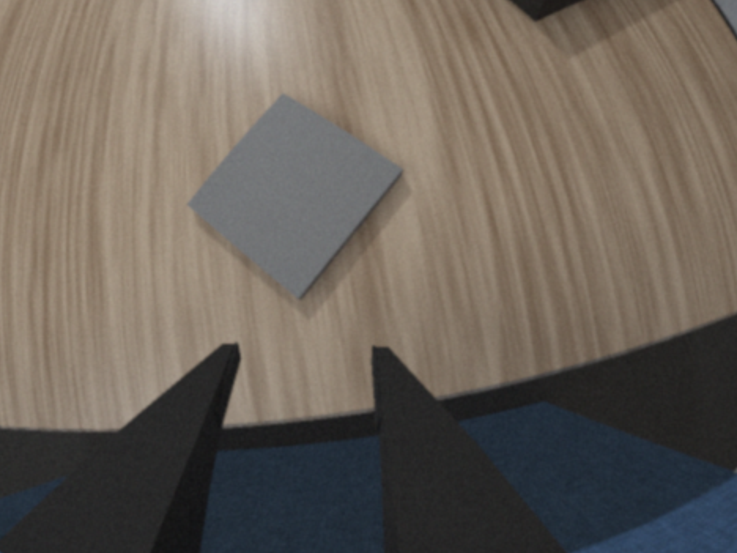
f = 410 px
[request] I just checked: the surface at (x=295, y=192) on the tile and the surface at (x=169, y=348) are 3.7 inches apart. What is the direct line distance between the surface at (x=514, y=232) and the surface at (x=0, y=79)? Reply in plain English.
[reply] I get 16.2 inches.
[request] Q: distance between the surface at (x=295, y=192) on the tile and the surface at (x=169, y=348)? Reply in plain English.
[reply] I get 3.7 inches.
